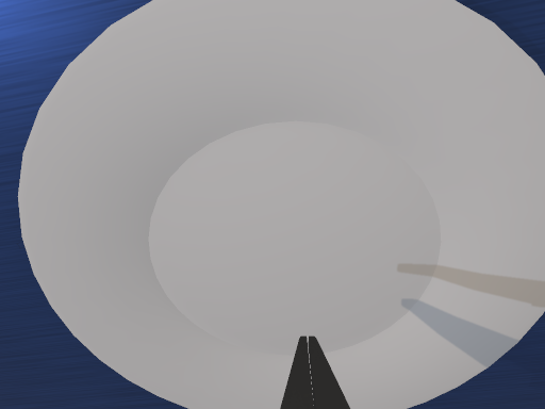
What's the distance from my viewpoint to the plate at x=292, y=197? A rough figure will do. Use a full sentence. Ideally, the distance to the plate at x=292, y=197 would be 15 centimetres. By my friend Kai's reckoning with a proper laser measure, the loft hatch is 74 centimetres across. Along the camera's viewing axis, the plate at x=292, y=197 is 16 centimetres out.
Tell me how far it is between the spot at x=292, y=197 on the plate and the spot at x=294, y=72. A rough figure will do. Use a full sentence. In the real scene, the spot at x=292, y=197 on the plate and the spot at x=294, y=72 are separated by 5 centimetres, point to point.
